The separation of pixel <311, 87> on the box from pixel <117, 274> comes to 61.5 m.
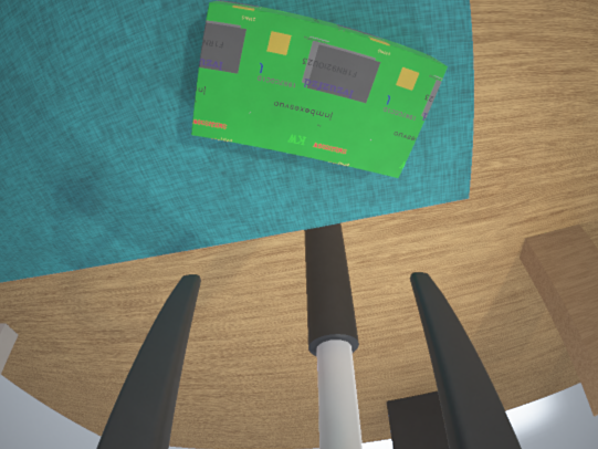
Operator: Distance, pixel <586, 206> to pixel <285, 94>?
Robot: 67.8 inches
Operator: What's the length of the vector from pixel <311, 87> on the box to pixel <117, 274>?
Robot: About 61.5 inches, going by the photo. Is 61.5 m a typo?
